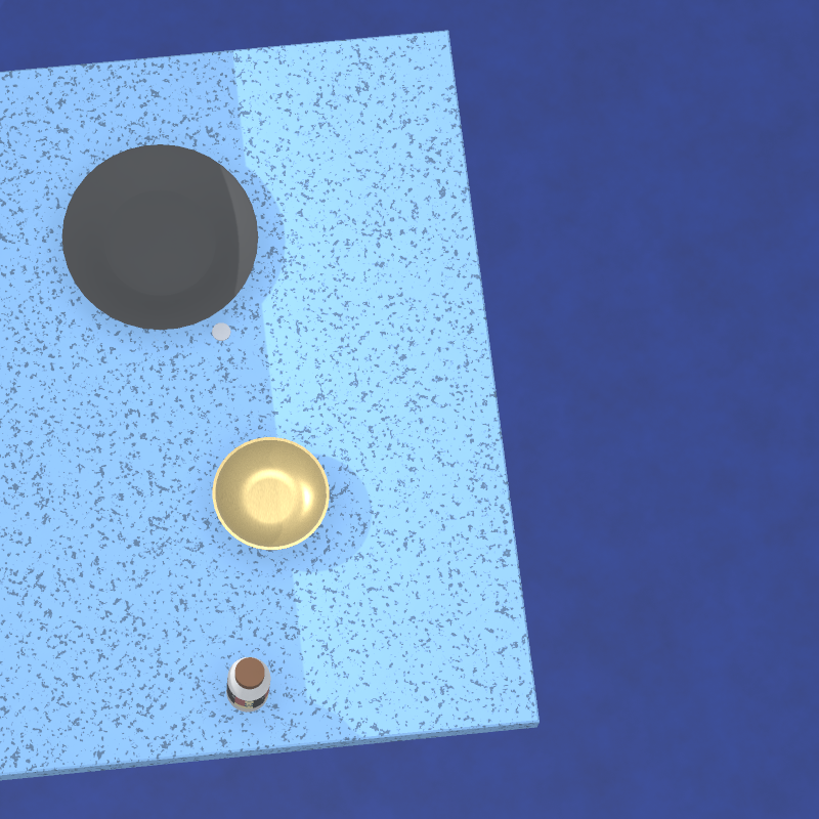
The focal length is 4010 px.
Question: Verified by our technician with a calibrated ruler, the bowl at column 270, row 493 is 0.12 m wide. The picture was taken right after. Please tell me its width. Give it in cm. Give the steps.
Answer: Actual span = 12.0 cm (from the question)
No estimate is needed, so the answer is 12.0 cm.
